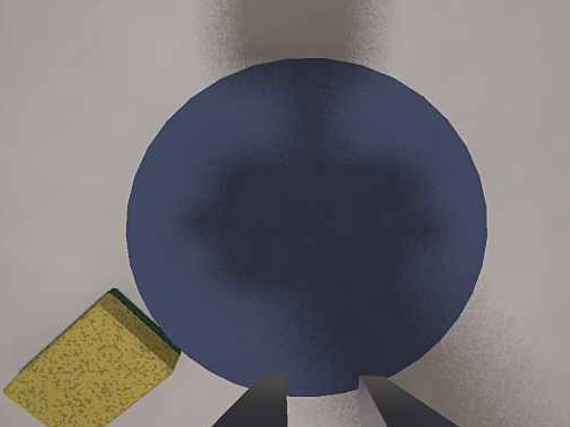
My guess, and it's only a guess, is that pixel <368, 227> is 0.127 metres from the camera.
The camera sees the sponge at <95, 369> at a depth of 0.244 metres.
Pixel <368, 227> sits 0.239 metres from the camera.
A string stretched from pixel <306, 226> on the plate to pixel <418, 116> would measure 0.084 metres.
